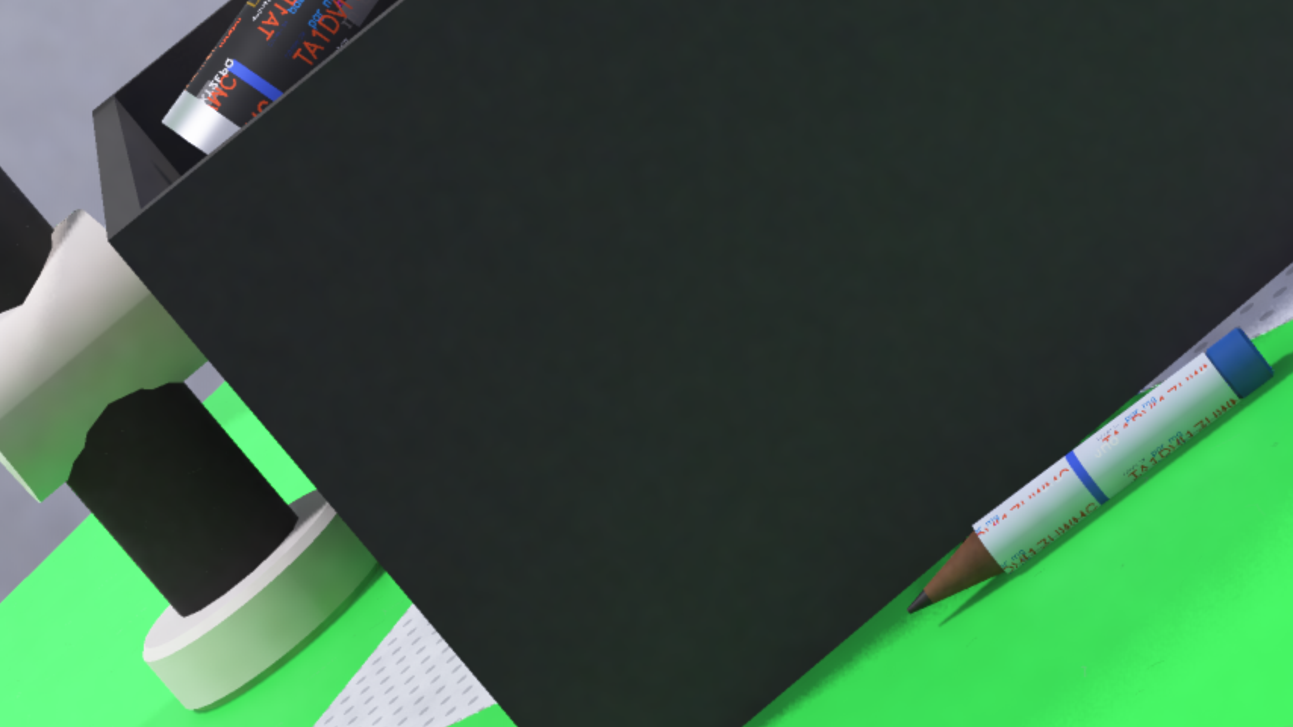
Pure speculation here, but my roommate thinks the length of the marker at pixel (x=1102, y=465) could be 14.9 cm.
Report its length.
11.8 cm

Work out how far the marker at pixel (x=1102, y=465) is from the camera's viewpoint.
96.4 cm

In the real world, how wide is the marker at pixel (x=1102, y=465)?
1.6 cm

